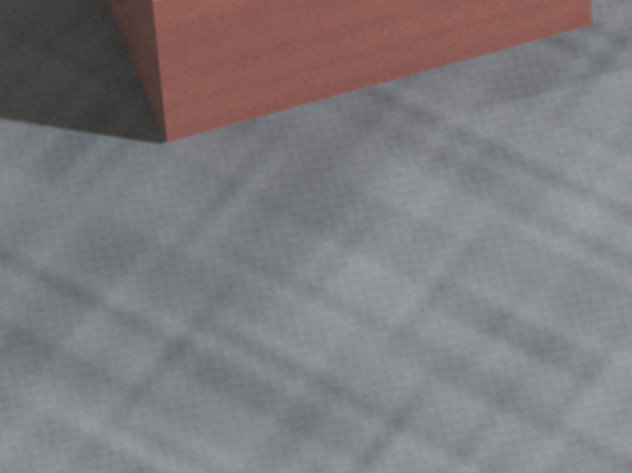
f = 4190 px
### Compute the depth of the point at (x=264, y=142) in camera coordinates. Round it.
about 21 inches

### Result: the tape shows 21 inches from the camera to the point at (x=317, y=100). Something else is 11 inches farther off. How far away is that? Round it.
32 inches

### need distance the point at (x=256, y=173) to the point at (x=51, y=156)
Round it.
about 1 inch

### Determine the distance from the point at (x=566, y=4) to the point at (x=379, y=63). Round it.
about 1 inch

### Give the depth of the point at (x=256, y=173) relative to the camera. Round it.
about 21 inches

